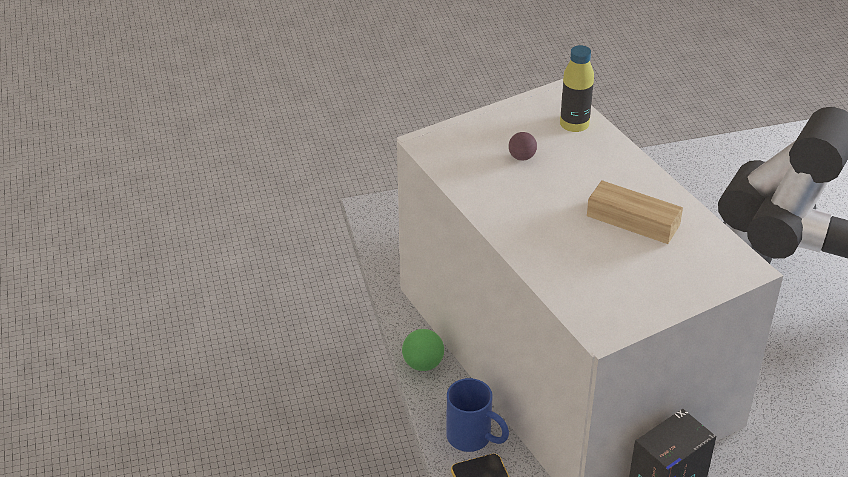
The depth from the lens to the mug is 191 cm.
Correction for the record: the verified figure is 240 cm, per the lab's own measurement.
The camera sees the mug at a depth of 240 cm.
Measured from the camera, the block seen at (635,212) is 229 cm away.
